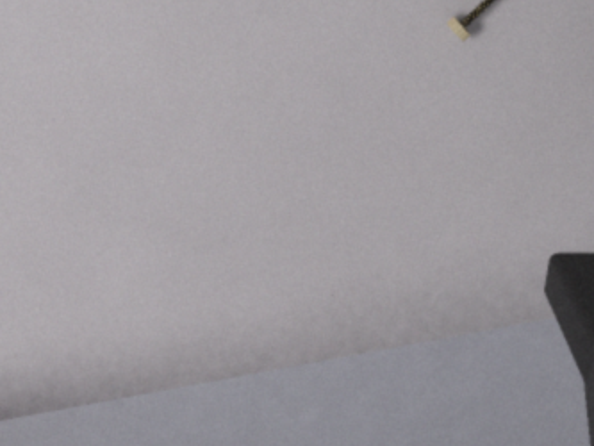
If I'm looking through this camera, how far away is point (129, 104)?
245mm
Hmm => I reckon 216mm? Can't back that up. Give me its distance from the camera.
245mm
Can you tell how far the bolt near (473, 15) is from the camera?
207mm
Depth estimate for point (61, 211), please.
277mm
